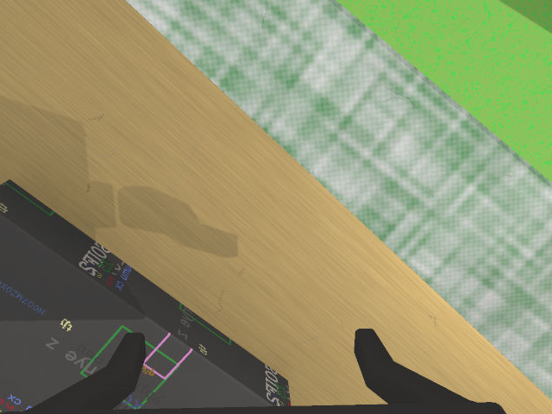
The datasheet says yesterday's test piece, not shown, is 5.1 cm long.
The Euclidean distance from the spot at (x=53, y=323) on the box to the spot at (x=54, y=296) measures 1 cm.
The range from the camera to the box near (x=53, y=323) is 19 cm.
